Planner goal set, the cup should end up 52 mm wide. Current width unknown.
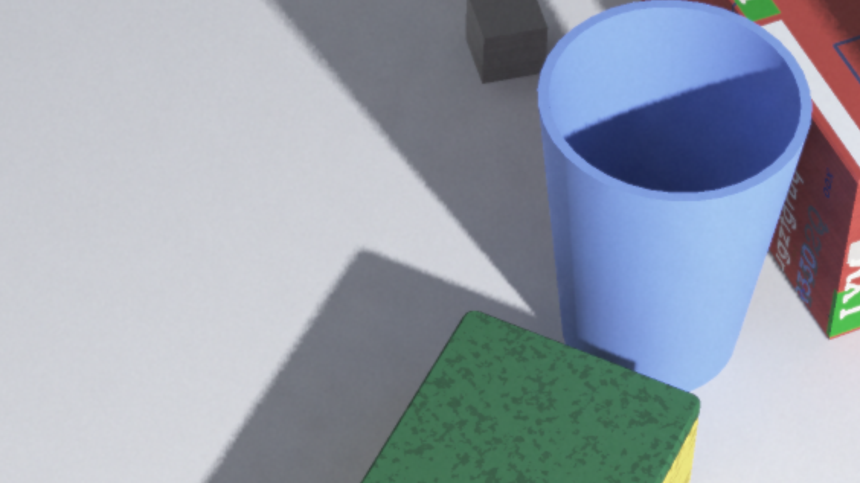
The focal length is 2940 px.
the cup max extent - 109 mm.
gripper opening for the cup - 69 mm.
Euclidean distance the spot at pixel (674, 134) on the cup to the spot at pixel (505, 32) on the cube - 94 mm.
